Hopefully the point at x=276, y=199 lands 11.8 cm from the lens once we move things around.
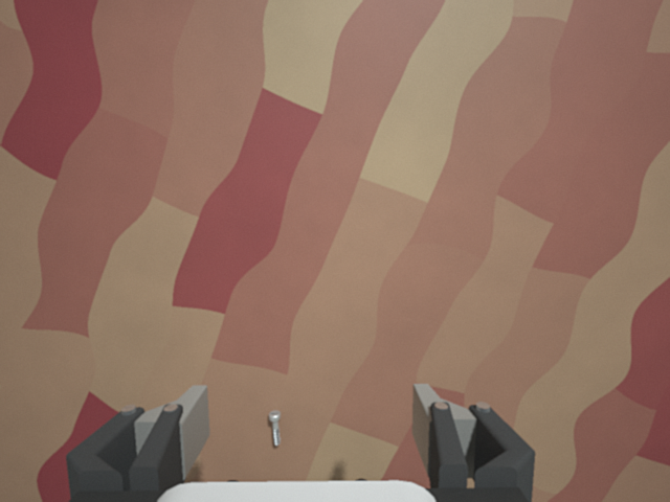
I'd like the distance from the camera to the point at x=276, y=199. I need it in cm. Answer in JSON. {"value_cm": 21.5}
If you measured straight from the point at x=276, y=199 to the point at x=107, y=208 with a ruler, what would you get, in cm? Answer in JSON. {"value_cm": 10.2}
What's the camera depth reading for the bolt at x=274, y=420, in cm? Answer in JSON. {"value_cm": 23}
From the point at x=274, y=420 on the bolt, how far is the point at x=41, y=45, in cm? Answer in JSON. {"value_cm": 26}
